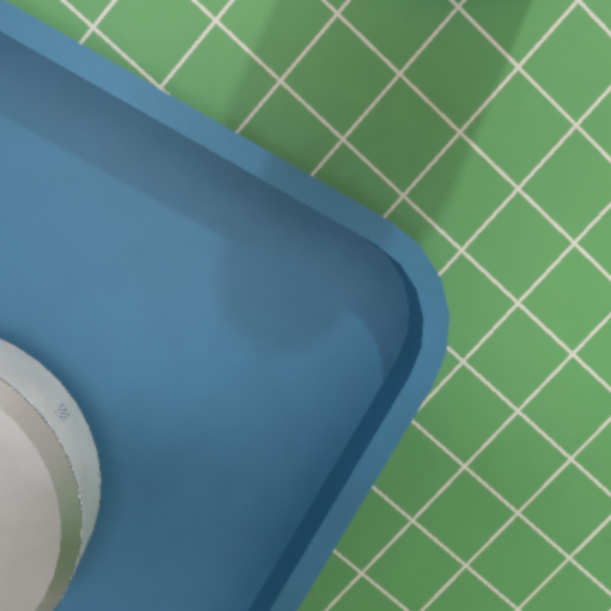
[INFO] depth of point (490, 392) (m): 0.237
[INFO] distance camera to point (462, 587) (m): 0.246
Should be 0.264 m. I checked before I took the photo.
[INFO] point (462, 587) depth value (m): 0.264
